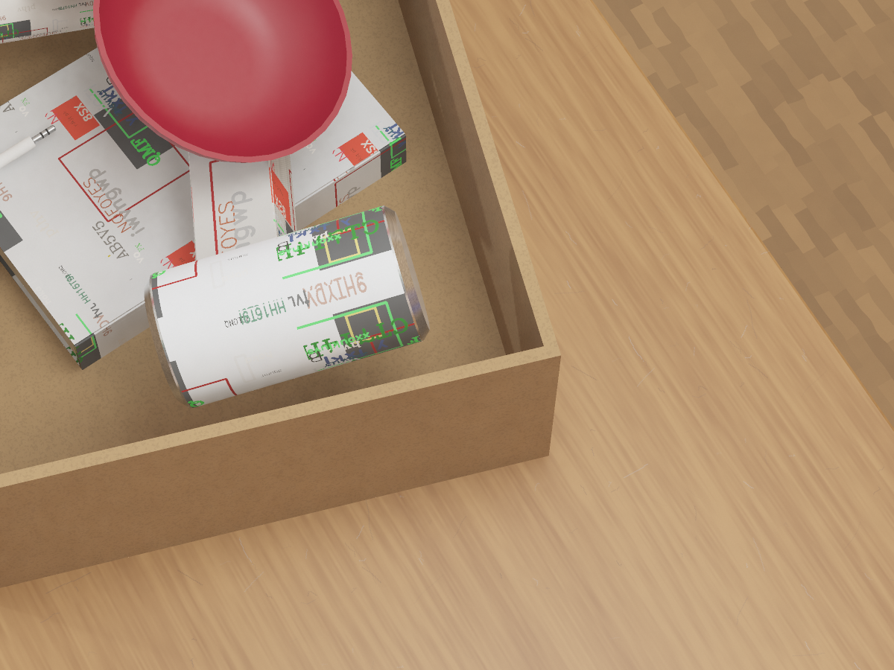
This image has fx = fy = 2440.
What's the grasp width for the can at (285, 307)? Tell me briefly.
Measured across, the can at (285, 307) comes to 6.5 cm.

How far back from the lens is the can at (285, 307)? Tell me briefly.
The depth of the can at (285, 307) is 111.2 cm.

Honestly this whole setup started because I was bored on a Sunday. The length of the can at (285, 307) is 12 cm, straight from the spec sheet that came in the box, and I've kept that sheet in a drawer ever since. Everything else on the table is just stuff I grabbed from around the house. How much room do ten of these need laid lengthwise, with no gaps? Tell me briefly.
It works out to 120 cm.

